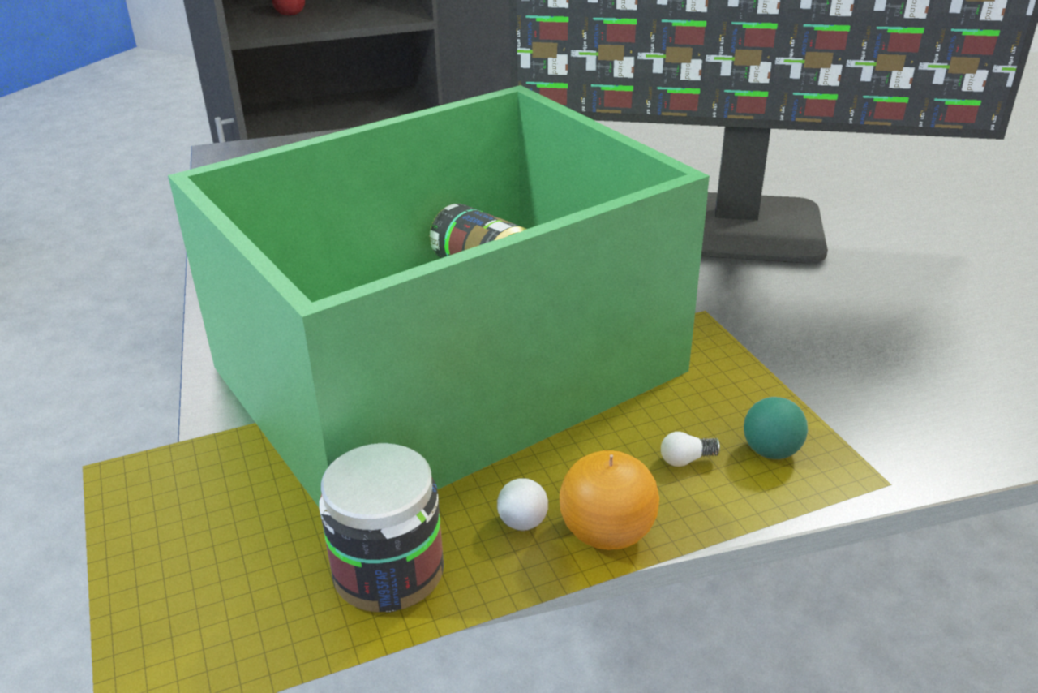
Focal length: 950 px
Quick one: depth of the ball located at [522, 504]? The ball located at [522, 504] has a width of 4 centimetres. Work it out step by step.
Physical size ~ 4.0 cm (as stated)
Endpoints: (497, 504), (547, 504)
Size in pixels = 547 - 497 = 50 px
Distance = focal length * physical size / size in pixels = 950 * 4.0 / 50 = 76.0 cm
